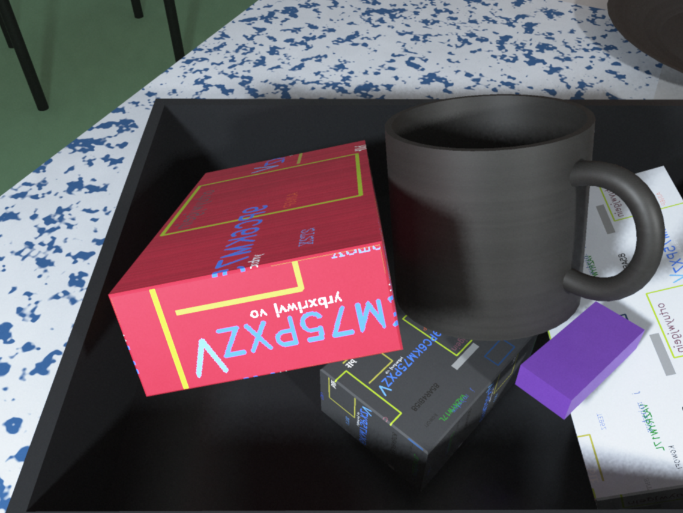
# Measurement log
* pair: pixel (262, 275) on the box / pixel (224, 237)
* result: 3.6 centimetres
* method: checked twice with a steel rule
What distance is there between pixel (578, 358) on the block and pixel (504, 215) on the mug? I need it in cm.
About 6.3 centimetres
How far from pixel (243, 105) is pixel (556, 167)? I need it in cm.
About 18 centimetres
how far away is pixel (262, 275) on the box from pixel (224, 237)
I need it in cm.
3.6 centimetres
